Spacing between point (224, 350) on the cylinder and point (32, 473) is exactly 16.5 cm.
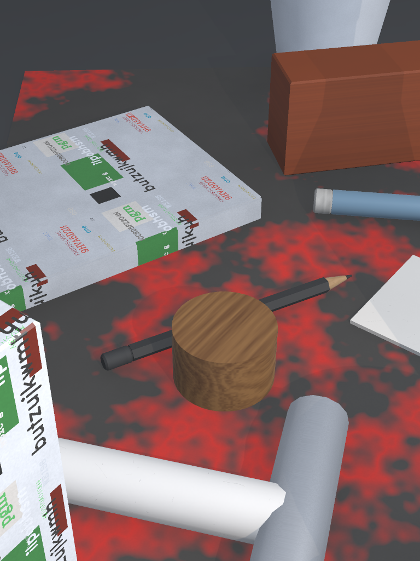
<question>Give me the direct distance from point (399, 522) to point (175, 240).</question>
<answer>I get 20.5 cm.</answer>
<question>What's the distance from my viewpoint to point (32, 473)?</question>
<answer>It's 24 cm away.</answer>
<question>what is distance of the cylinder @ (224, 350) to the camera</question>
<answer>39.4 cm.</answer>
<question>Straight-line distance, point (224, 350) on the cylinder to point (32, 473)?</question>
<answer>16.5 cm</answer>
